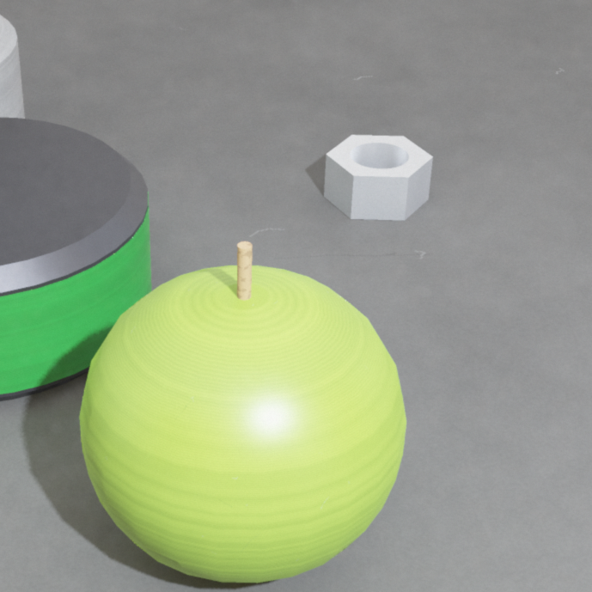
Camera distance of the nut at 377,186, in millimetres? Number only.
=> 351
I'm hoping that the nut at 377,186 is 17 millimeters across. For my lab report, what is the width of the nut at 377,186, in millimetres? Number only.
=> 29
